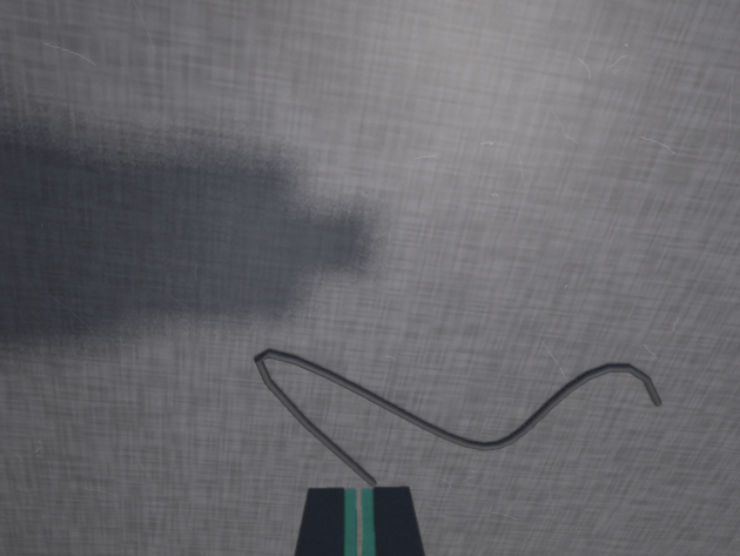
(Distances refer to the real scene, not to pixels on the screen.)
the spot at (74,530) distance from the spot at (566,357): 24.5 cm.
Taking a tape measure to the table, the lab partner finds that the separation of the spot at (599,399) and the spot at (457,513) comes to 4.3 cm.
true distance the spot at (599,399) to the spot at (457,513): 4.3 cm.
